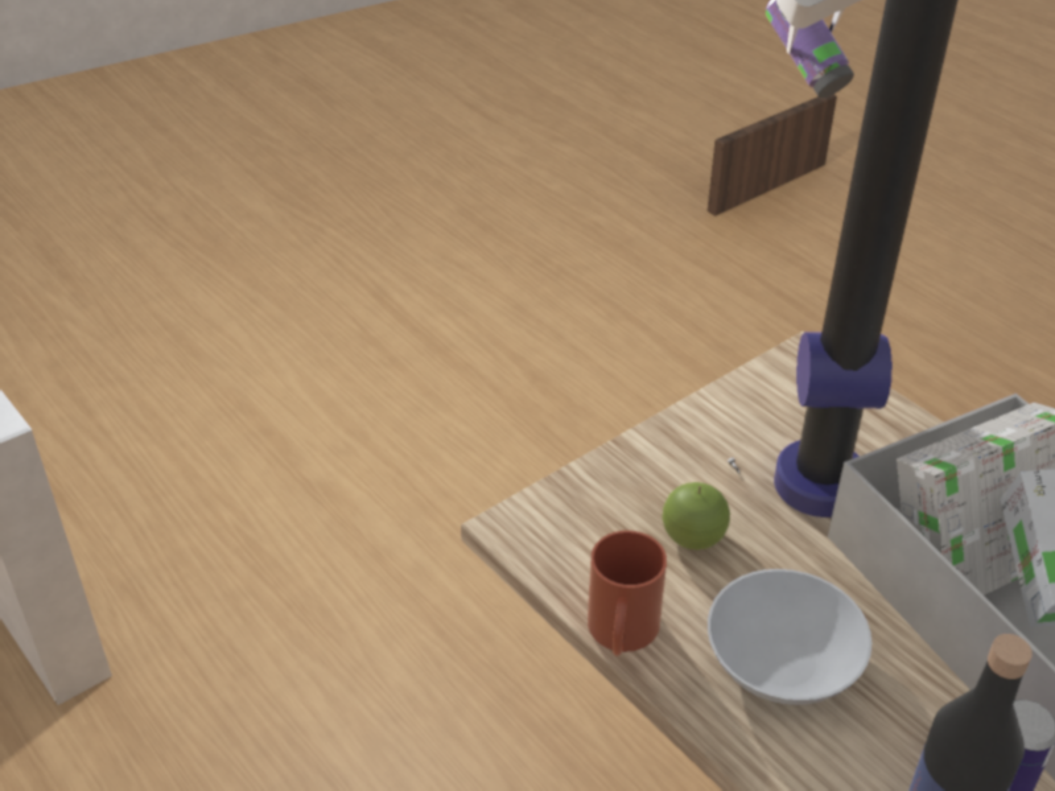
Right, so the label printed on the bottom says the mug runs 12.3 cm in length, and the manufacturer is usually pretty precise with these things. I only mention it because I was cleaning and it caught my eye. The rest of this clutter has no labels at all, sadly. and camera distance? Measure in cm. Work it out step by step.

Physical size = 12.3 cm (as stated)
Edges: (623, 652), (630, 532)
Size in pixels = sqrt((630 - 623)**2 + (652 - 532)**2) = 120 px
Focal length ~ 1260 px
Distance from the camera = focal length * physical size / size in pixels = 1260 * 12.3 / 120 = 129.2 cm
